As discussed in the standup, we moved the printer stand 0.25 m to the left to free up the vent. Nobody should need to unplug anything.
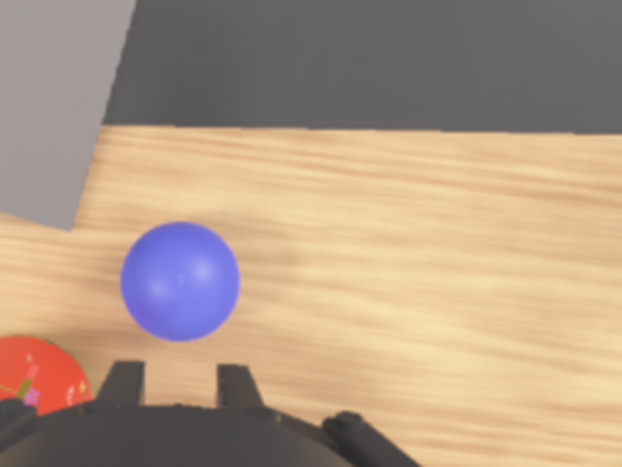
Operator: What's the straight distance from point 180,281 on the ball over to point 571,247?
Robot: 0.143 m
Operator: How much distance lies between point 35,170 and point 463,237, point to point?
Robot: 0.152 m
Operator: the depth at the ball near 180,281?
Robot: 0.243 m
